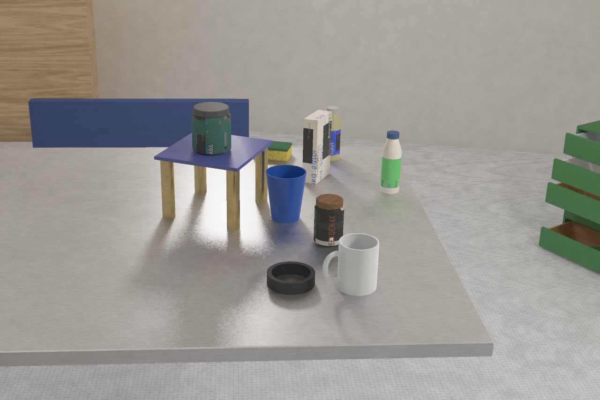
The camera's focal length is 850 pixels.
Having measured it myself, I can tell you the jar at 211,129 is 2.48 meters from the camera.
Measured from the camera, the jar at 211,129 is 2.48 meters away.
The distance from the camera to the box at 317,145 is 2.82 meters.
